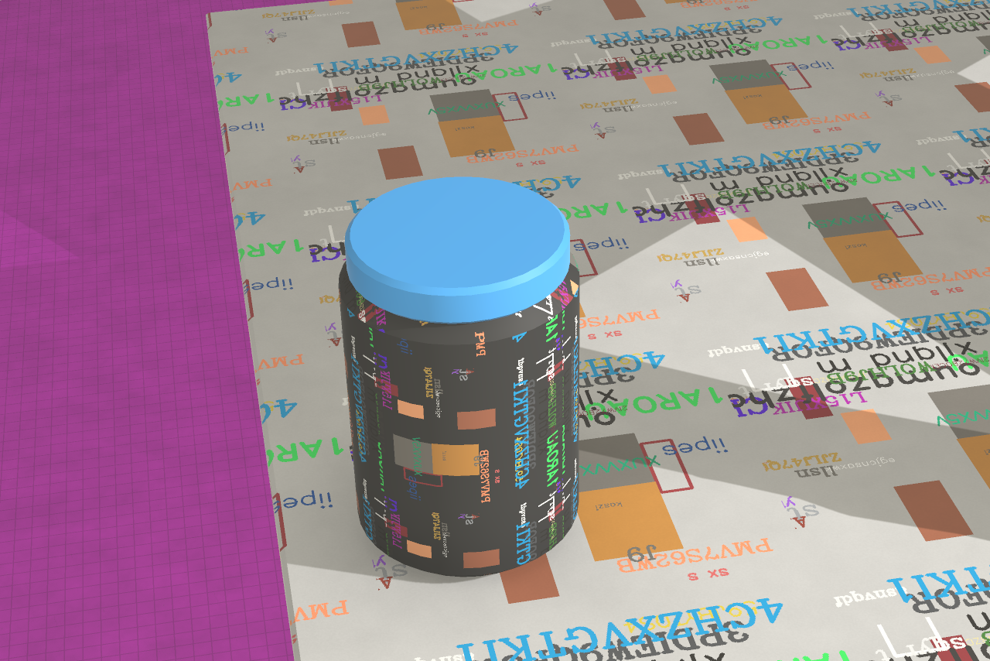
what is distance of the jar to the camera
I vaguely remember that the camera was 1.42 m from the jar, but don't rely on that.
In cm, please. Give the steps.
Actual span ≈ 8.6 cm
Edge pixels: (346, 376), (578, 376)
Apparent span = 578 - 346 = 232 px
Focal length ≈ 1780 px
Depth = focal length × actual span / apparent span = 1780 × 8.6 / 232 = 66.0 cm
